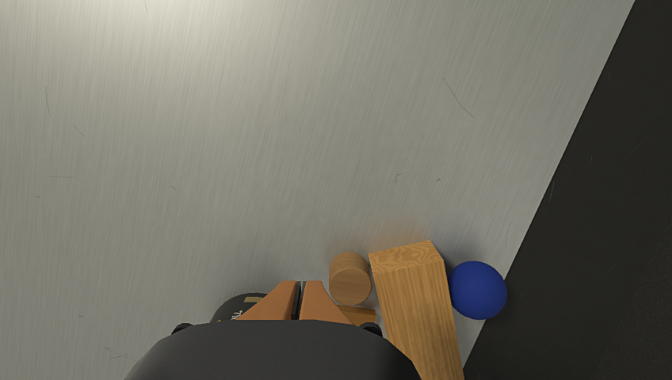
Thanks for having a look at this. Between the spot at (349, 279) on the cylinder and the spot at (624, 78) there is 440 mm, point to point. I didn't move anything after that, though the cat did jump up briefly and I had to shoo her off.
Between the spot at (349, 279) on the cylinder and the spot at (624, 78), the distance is 440 mm.
